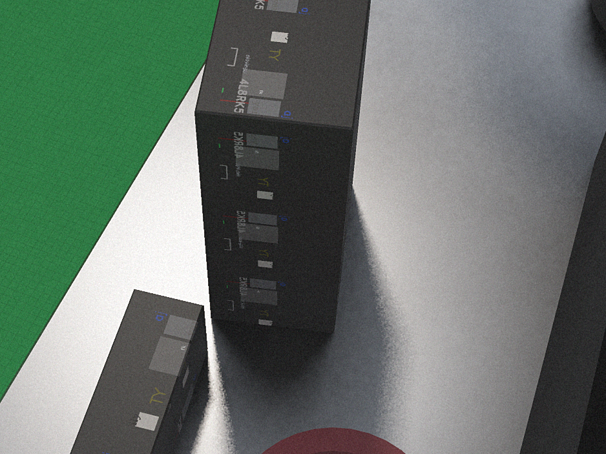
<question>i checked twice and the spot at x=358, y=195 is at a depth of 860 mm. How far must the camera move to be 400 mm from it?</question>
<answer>Going by the figure you gave, it's 460 mm.</answer>
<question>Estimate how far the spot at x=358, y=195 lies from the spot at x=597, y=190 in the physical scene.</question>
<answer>It comes to 178 mm.</answer>
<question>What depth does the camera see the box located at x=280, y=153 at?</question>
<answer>641 mm from the camera.</answer>
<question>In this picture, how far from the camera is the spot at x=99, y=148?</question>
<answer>It's 2355 mm away.</answer>
